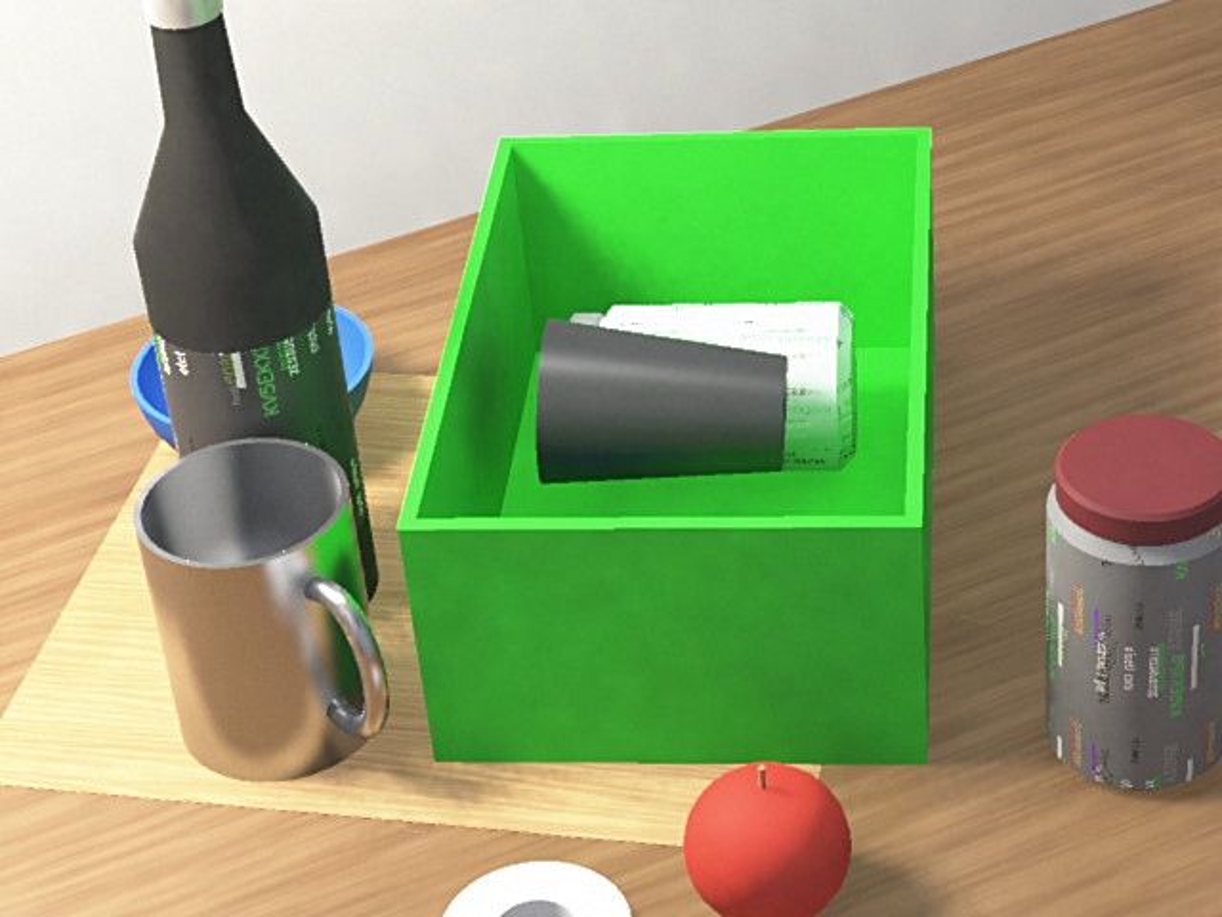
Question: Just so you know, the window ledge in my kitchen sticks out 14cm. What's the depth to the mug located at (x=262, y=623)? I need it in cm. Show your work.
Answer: True span: about 8.3 cm
Opposite edges: (159, 631), (365, 589)
Apparent span = sqrt((365 - 159)^2 + (631 - 589)^2) = 210 px
Focal length: about 2880 px
Distance = focal length * true span / apparent span = 2880 * 8.3 / 210 = 113.8 cm
